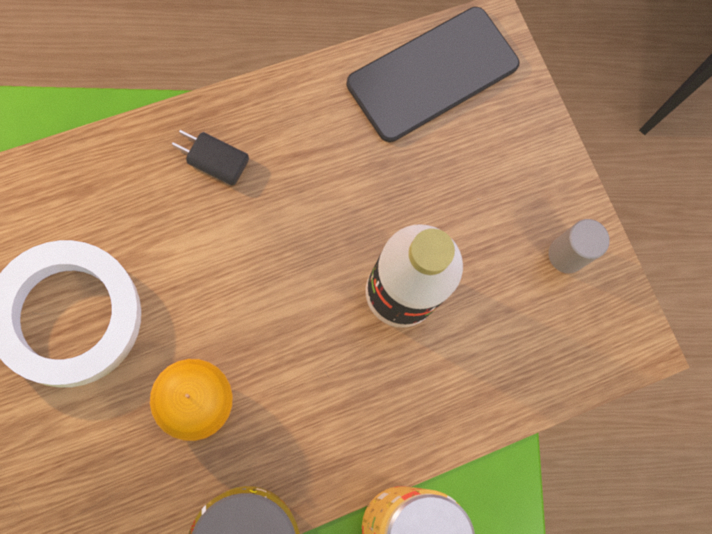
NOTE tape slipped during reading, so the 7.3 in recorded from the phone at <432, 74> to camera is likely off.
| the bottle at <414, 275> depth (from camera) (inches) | 23.2 |
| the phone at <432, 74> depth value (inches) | 29.5 |
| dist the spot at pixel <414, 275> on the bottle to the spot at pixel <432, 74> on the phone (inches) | 9.5 |
